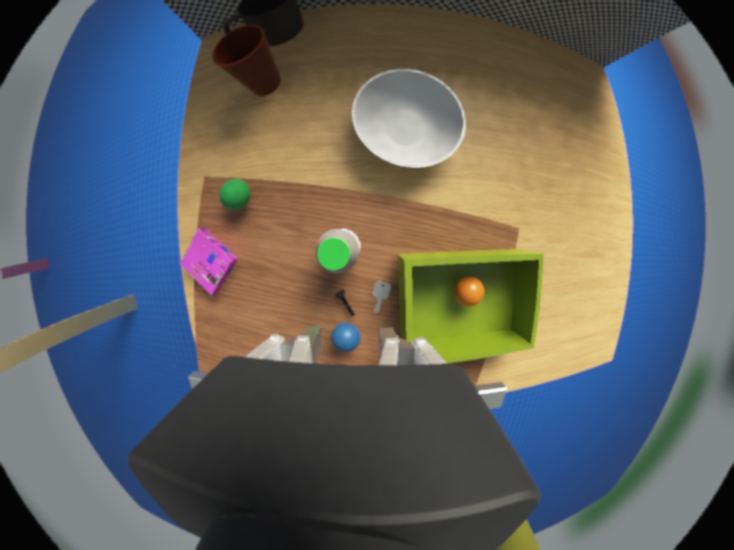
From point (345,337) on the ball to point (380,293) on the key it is 7.3 cm.
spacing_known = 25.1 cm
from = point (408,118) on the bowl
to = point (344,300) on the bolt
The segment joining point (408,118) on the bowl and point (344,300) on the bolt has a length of 25.1 cm.
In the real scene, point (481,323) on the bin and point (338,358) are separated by 20.6 cm, point to point.
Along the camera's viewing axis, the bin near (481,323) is 33.3 cm out.
